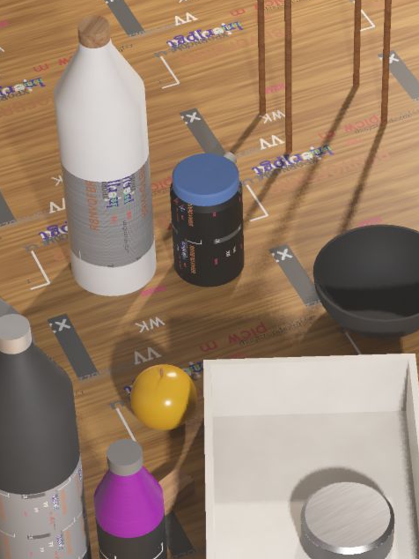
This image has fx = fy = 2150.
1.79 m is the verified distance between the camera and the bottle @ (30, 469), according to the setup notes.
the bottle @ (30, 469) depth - 1.79 m
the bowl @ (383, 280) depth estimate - 2.2 m
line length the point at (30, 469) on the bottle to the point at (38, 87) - 0.76 m
